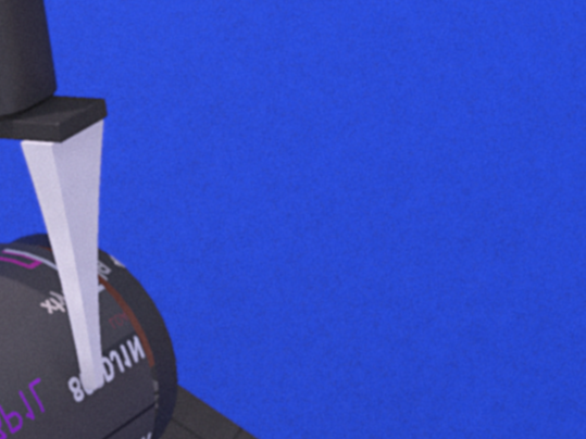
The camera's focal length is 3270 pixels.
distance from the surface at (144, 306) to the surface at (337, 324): 883 millimeters
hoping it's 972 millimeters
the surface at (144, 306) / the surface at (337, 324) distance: 883 millimeters
